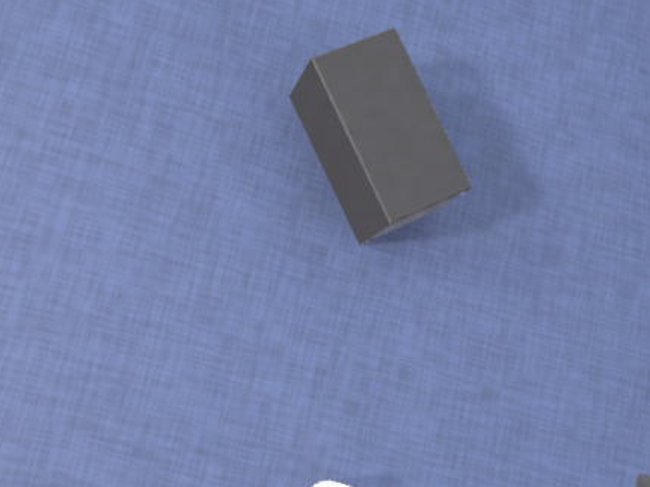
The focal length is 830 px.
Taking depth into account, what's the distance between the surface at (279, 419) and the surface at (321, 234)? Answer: Around 3.1in
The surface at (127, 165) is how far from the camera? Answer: Around 13.1in
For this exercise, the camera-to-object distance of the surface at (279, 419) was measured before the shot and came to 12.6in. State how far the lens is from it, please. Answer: 12.6in
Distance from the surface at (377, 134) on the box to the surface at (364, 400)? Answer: Around 4.1in
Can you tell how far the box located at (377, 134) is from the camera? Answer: Around 12.2in
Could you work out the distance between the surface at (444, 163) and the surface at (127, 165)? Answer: Around 4.8in
